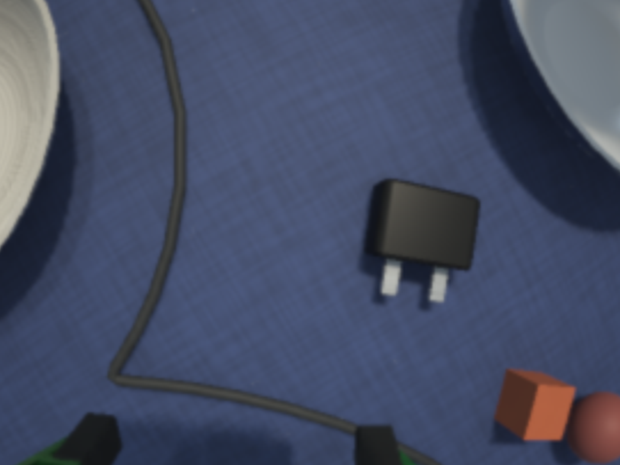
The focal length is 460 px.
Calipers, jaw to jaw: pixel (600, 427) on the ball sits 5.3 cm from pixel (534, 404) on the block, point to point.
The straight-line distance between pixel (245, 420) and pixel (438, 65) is 21.5 cm.
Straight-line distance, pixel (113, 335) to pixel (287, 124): 13.6 cm.
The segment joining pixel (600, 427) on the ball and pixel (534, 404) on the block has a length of 5.3 cm.
